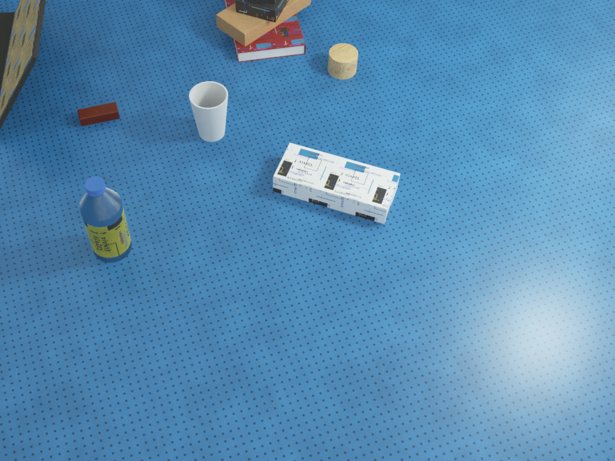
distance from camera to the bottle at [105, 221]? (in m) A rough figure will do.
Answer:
1.2
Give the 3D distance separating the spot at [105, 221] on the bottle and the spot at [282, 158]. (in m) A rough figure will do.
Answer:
0.3
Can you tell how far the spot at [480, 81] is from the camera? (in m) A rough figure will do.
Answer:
1.6
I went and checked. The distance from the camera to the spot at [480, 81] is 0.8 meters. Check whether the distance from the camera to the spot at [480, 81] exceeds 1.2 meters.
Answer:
no
